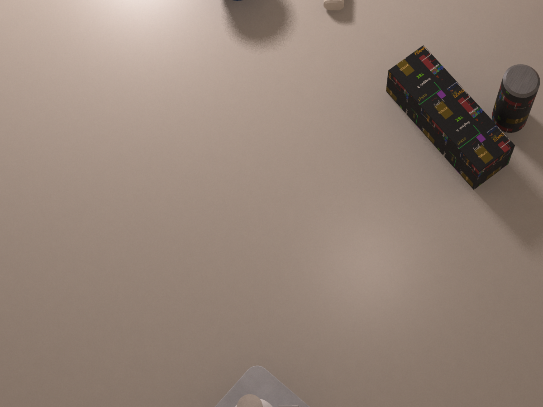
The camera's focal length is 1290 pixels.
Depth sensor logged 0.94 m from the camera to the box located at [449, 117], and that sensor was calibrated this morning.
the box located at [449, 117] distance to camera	0.94 m
